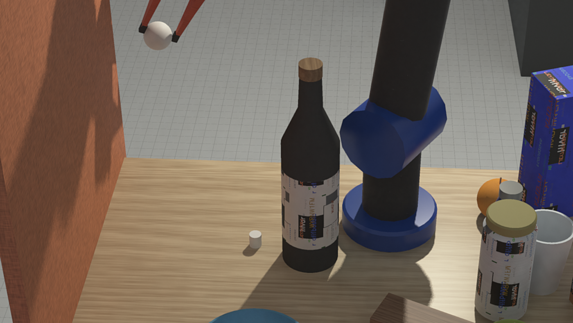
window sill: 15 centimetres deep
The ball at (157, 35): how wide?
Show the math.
Distance ≈ 175.9 cm
Edges: (146, 29), (170, 42)
Size in the image = √((170 - 146)² + (42 - 29)²) = 27 px
Focal length ≈ 1190 px
Physical size = distance × size in the image / focal length = 175.9 × 27 / 1190 = 4.0 cm
